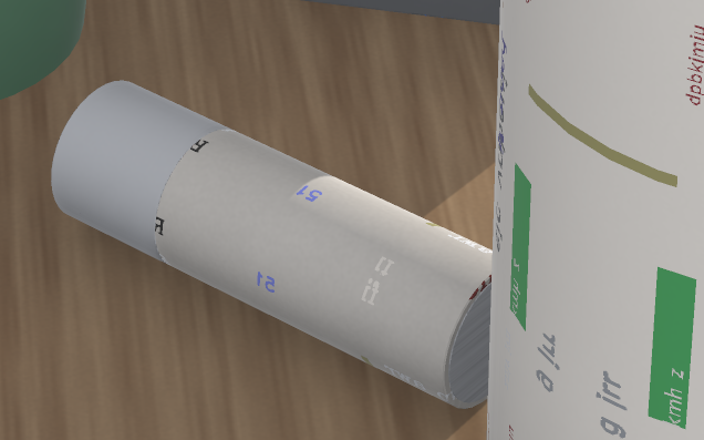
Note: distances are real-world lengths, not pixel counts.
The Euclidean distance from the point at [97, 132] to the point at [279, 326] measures 0.037 meters.
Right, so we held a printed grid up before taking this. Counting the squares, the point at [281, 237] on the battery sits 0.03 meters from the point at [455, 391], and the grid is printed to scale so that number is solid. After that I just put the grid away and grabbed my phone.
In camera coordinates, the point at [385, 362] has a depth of 0.461 meters.
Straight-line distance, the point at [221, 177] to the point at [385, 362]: 0.033 meters.
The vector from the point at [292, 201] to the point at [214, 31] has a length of 0.072 meters.
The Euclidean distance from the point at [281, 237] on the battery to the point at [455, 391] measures 0.03 meters.
